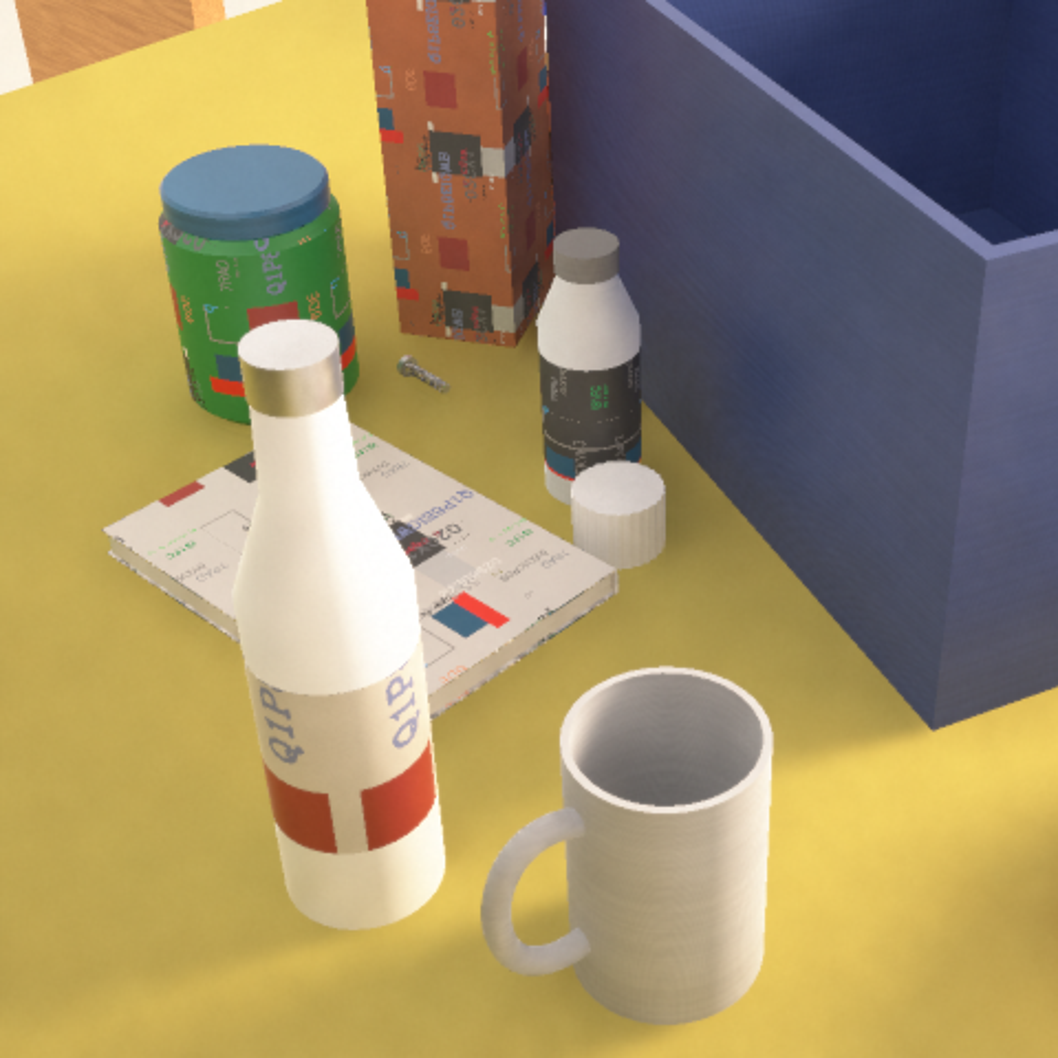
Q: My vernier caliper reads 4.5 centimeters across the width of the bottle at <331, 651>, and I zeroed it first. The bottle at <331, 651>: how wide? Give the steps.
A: Actual size = 4.5 cm (given)
No estimate is needed, so the answer is 4.5 cm.
